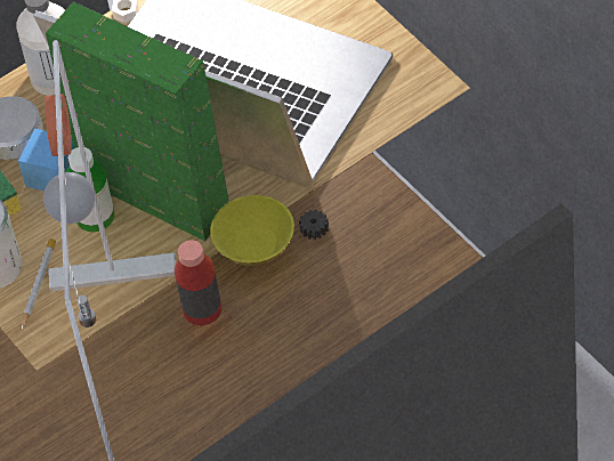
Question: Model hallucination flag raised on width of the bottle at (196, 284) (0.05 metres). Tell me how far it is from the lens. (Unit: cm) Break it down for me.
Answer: Actual span: about 4.8 cm
Edge pixels: (177, 286), (216, 278)
Span in the image = sqrt((216 - 177)^2 + (286 - 278)^2) = 40 px
Focal length: about 2720 px
Distance = focal length * actual span / span in the image = 2720 * 4.8 / 40 = 326.4 cm
